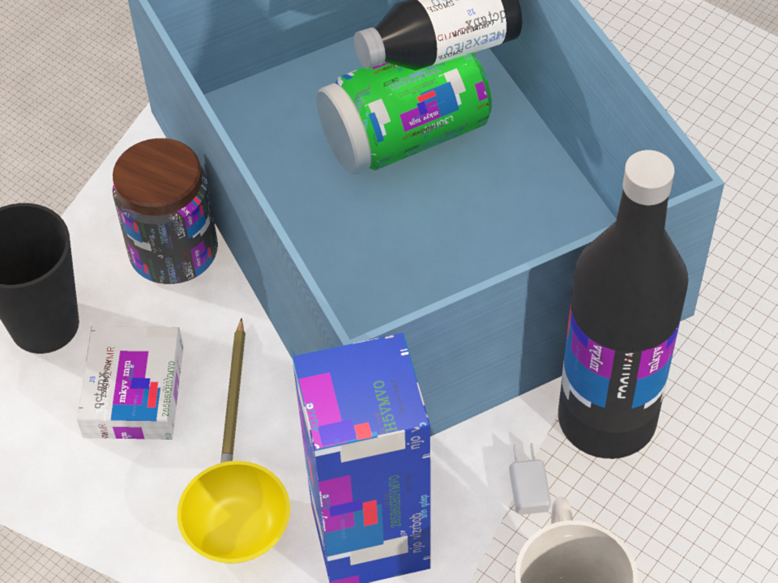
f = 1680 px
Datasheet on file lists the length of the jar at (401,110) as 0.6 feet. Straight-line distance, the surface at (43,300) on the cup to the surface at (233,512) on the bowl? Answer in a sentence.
The segment joining the surface at (43,300) on the cup and the surface at (233,512) on the bowl has a length of 0.9 feet.
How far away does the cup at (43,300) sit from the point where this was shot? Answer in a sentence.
In camera coordinates, the cup at (43,300) has a depth of 5.3 feet.
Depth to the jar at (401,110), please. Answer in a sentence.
Measured from the camera, the jar at (401,110) is 5.7 feet away.
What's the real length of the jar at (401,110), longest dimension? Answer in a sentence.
The span of the jar at (401,110) along its longest direction is 0.6 feet.
